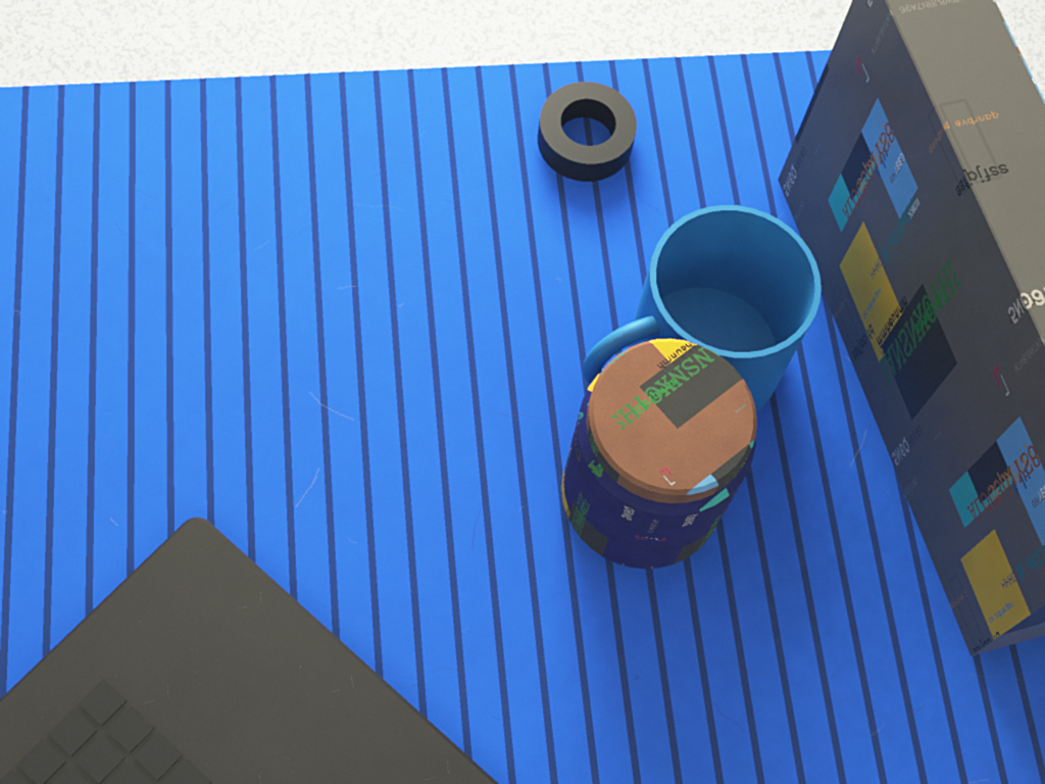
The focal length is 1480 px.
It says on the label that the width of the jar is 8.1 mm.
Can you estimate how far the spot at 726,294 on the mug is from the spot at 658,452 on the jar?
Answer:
18.3 cm.
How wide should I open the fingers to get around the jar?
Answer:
It looks closer to 8.1 cm, so I'd double-check that 8.1 mm.
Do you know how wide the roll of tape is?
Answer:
5.5 cm.
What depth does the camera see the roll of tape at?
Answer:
85.8 cm.
